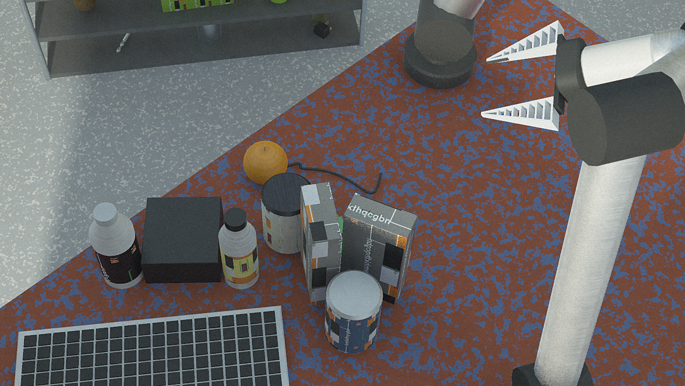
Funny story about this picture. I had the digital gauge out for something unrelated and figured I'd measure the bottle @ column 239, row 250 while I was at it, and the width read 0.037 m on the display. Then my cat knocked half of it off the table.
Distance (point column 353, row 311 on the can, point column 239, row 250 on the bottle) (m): 0.132
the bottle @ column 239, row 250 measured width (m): 0.037
